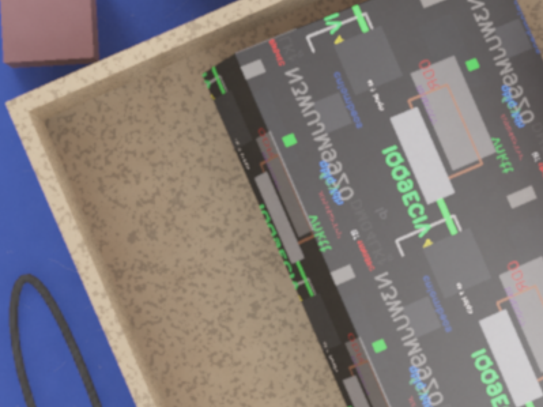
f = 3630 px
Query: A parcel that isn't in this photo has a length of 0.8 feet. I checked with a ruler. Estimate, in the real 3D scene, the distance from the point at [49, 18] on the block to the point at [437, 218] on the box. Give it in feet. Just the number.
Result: 0.9
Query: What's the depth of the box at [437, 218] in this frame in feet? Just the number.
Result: 7.2
